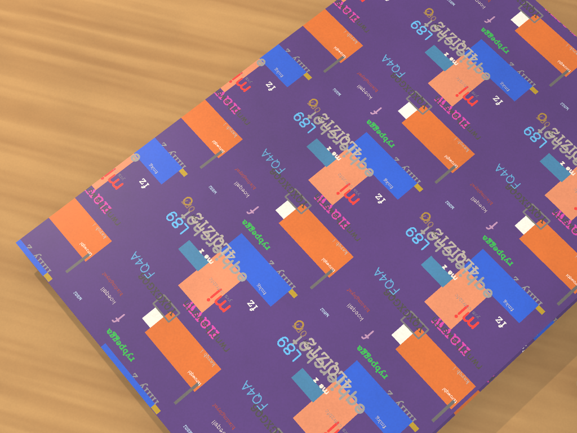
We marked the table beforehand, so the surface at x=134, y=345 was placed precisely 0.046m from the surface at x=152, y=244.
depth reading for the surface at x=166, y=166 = 0.434m.
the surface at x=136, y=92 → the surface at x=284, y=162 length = 0.087m.
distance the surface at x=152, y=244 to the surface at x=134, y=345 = 0.046m.
